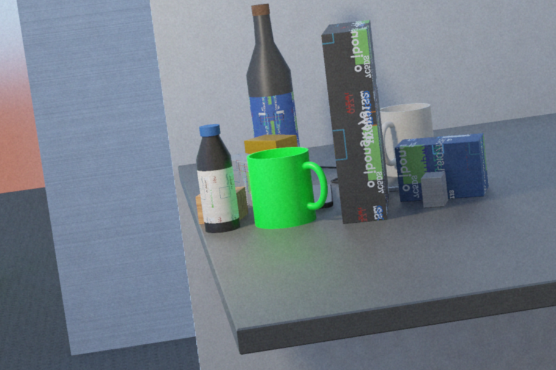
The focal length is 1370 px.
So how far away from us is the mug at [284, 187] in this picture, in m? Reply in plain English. I'd estimate 1.95 m.
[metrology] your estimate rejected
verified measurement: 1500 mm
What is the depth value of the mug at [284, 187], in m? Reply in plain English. I'll go with the given 1.5 m.
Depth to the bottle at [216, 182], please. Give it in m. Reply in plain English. That's 1.51 m.
